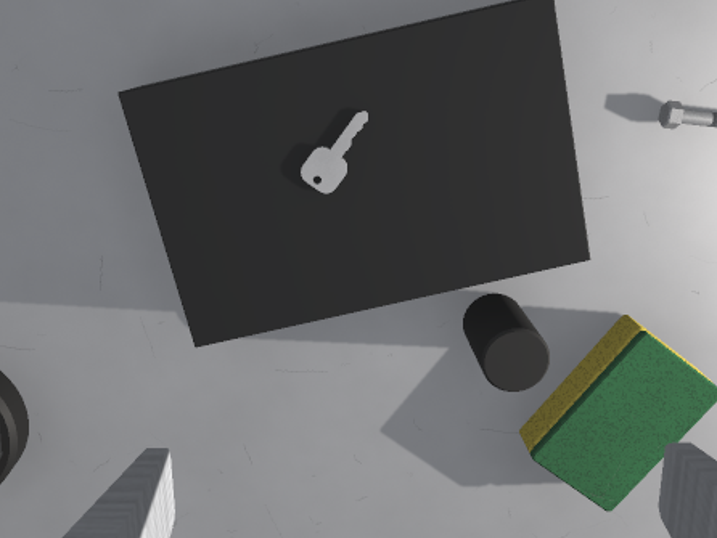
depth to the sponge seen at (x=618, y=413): 418 mm
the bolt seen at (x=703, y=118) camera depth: 392 mm
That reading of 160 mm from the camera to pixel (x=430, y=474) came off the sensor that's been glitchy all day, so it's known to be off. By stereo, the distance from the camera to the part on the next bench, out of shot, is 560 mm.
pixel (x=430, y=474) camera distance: 460 mm
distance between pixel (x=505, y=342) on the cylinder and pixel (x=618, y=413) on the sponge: 92 mm
